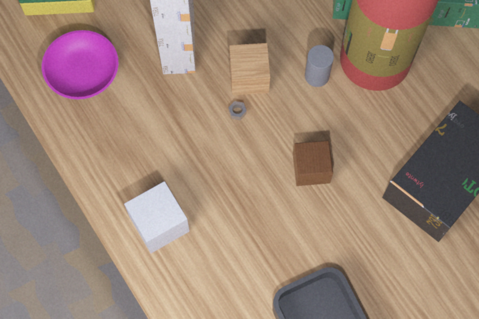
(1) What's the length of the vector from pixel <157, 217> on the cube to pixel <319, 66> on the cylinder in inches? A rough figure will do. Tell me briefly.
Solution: Around 10 inches, point to point.
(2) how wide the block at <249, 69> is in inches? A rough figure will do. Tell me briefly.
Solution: I'd put it at 2 inches.
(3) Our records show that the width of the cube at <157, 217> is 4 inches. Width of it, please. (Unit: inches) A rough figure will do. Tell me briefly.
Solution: 4 inches
